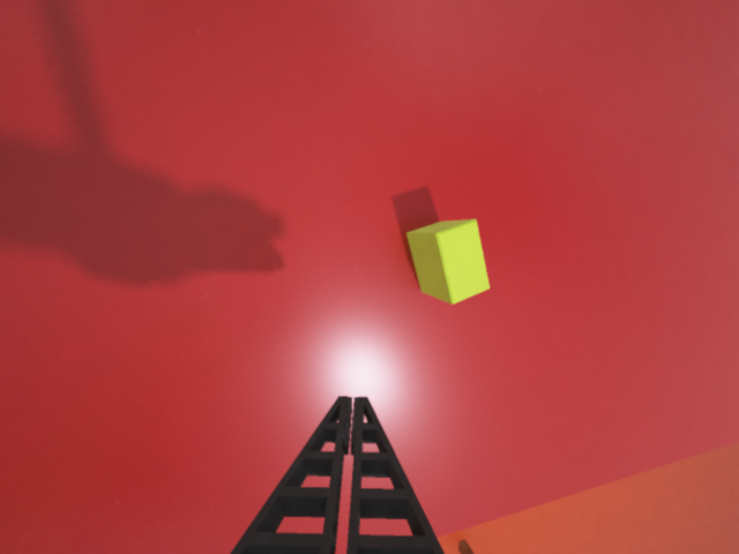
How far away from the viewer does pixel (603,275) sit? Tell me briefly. Its depth is about 32.1 centimetres.
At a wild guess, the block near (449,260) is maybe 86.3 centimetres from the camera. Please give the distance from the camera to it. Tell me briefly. Depth: 20.1 centimetres.
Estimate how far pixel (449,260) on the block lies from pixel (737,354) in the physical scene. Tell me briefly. Approximately 57 centimetres.
